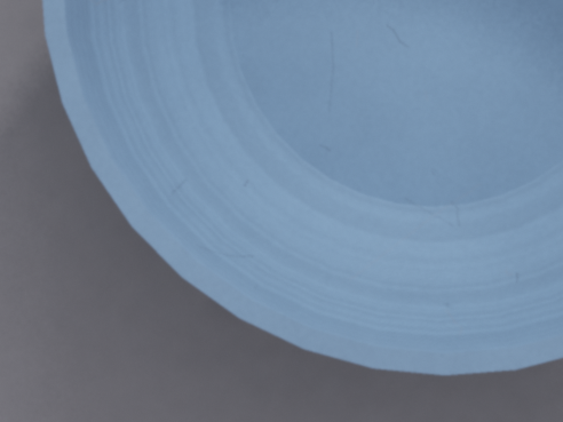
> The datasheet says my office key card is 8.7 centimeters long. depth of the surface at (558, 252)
about 44.4 centimeters
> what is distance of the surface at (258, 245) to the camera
about 44 centimeters
